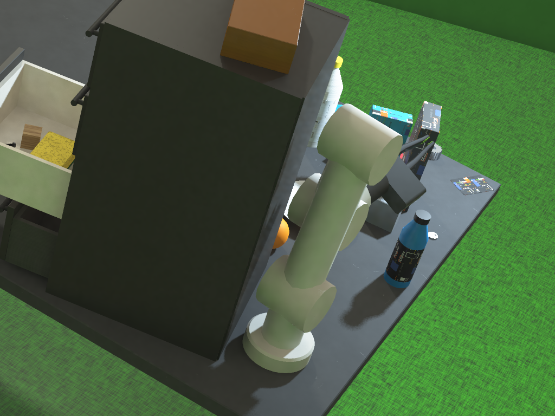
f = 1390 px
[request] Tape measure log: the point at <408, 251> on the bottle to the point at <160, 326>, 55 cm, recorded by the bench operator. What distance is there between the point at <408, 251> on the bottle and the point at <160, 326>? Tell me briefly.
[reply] Straight line: 55 cm.
